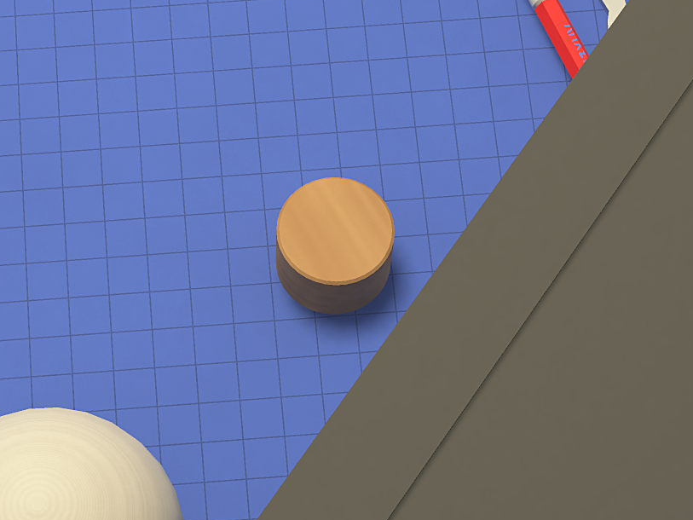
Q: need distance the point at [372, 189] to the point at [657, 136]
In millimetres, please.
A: 323 millimetres
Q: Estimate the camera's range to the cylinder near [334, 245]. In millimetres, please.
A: 607 millimetres
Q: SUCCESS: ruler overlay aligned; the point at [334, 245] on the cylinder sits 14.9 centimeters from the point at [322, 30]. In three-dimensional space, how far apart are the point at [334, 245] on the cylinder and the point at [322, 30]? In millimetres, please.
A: 149 millimetres
